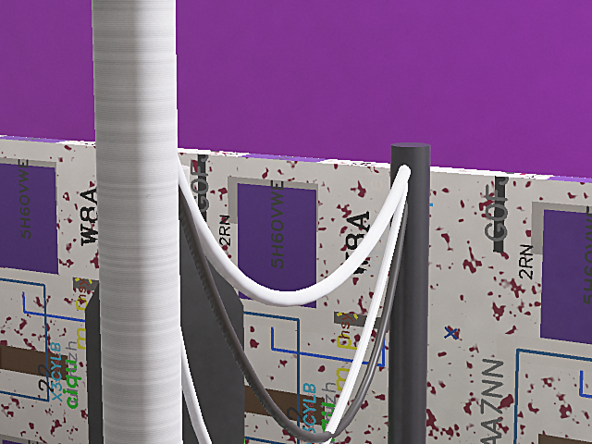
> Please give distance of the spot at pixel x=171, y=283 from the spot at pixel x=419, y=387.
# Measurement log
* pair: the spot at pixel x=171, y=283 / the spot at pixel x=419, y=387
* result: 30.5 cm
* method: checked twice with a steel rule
30.5 cm
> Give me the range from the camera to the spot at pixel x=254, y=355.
102.8 cm
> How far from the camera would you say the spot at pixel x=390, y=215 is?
68.5 cm
